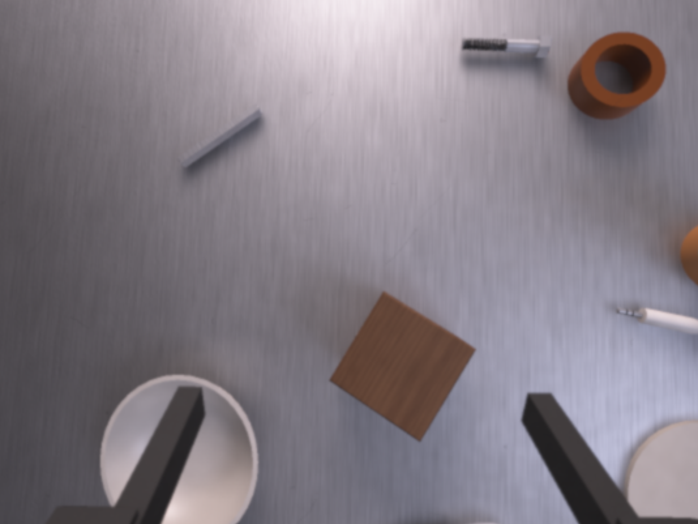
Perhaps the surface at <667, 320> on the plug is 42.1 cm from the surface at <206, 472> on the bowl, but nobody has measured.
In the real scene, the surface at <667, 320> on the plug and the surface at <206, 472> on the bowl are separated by 30.2 cm, point to point.
